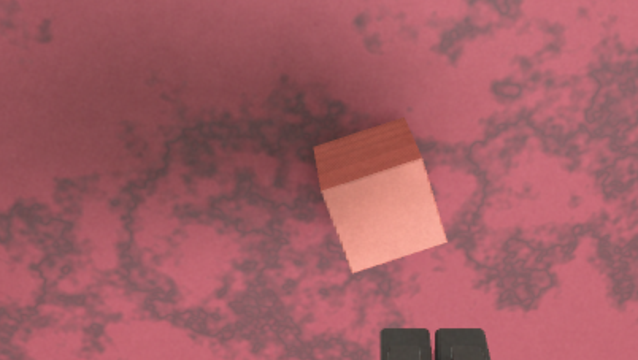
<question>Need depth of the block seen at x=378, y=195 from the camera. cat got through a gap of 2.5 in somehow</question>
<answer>8.1 in</answer>
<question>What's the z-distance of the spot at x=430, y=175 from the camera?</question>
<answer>9.3 in</answer>
